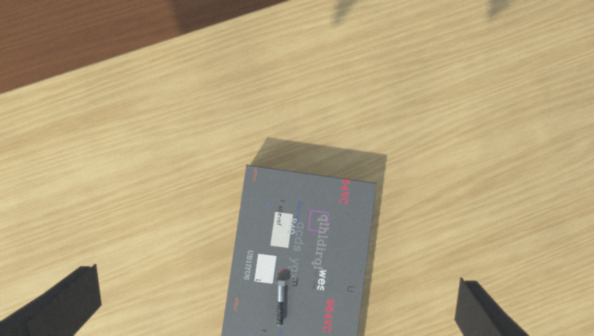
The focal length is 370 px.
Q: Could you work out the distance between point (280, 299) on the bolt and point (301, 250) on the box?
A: A string stretched from point (280, 299) on the bolt to point (301, 250) on the box would measure 0.036 m.
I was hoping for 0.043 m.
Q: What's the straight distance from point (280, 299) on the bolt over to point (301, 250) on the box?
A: The Euclidean distance from point (280, 299) on the bolt to point (301, 250) on the box measures 0.036 m.
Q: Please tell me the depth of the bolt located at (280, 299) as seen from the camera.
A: The distance between the lens and the bolt located at (280, 299) is 0.255 m.
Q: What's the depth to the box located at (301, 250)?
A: The box located at (301, 250) has a depth from the camera of 0.264 m.
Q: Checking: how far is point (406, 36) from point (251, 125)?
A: The straight-line distance between point (406, 36) and point (251, 125) is 0.147 m.
